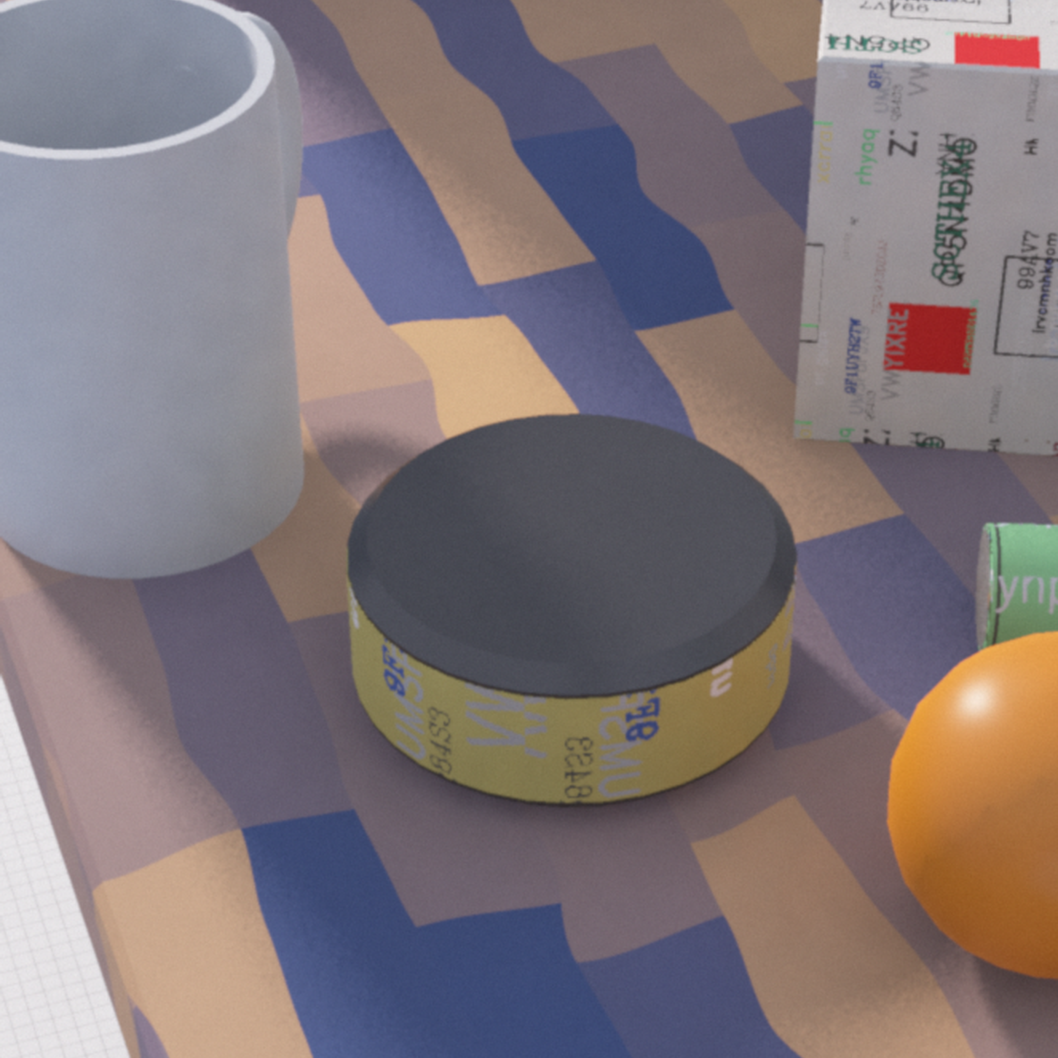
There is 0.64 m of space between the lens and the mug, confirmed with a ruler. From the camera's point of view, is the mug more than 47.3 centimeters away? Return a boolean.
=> True
